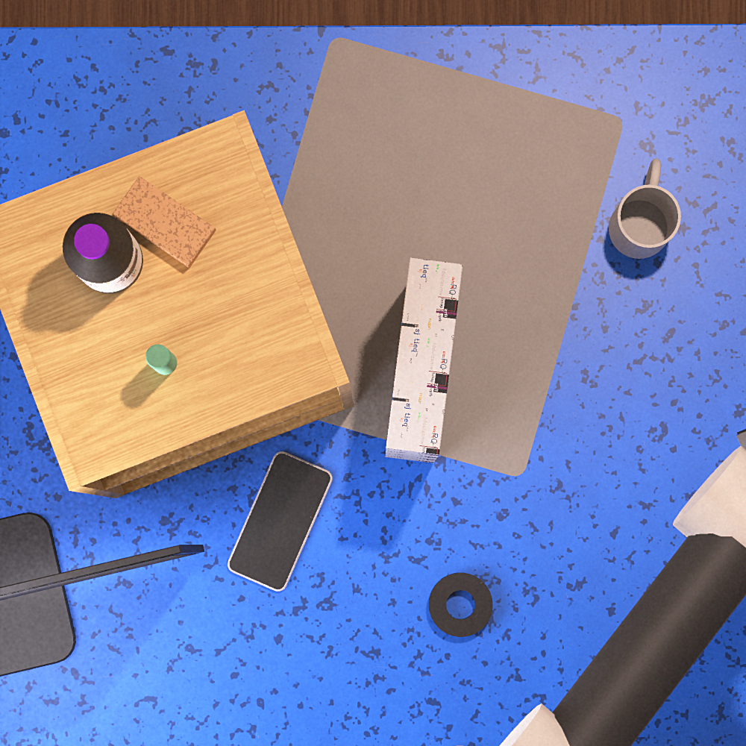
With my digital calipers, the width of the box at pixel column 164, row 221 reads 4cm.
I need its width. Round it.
4cm
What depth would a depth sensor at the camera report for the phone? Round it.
Approximately 261cm
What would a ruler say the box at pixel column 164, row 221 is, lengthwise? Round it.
Approximately 8cm
